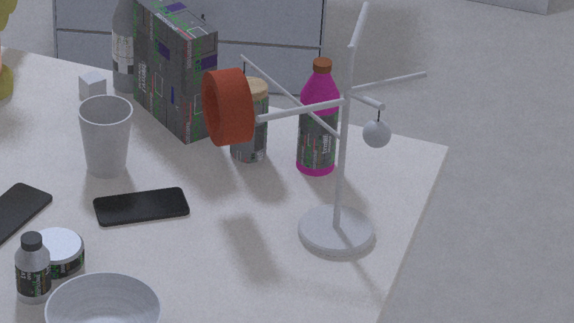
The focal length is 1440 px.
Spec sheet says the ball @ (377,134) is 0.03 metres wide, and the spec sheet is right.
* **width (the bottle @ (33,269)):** 0.04 metres.
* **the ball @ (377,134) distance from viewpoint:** 1.53 metres.
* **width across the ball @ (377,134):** 0.03 metres.
